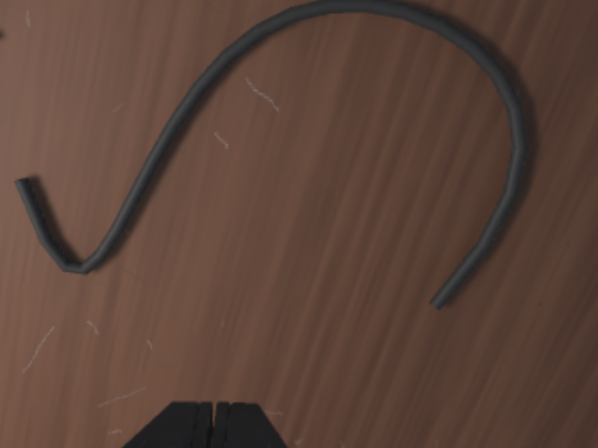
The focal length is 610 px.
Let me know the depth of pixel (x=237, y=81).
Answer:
246 millimeters
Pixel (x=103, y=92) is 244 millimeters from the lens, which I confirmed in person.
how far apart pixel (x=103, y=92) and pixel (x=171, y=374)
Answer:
131 millimeters
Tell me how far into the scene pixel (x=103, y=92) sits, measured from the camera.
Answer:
244 millimeters
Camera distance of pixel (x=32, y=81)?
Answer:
241 millimeters
